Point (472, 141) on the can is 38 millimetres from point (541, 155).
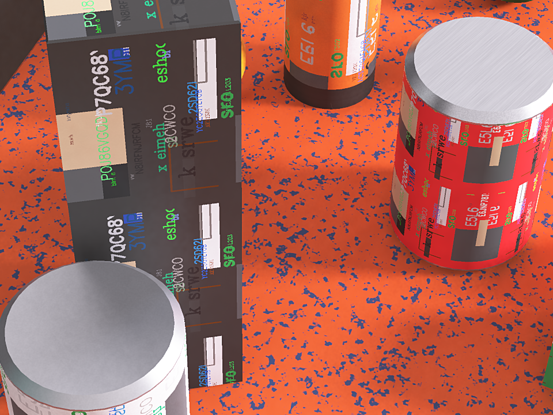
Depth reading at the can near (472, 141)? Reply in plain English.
574 millimetres.

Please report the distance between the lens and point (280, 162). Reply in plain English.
It's 678 millimetres away.

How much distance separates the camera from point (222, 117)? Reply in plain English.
483 millimetres.

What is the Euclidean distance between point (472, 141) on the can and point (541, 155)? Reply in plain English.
I get 38 millimetres.

